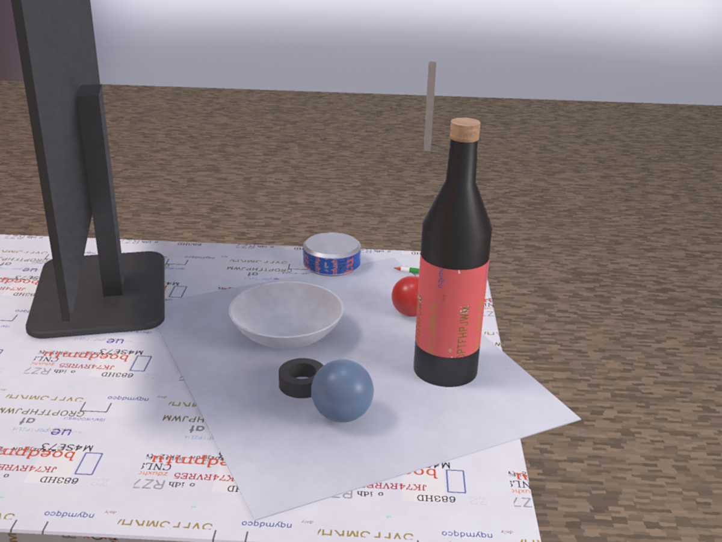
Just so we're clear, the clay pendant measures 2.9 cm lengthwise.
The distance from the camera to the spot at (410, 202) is 374 cm.
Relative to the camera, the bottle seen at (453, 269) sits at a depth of 88 cm.
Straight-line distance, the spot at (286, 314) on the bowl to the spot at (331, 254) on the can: 14 cm.
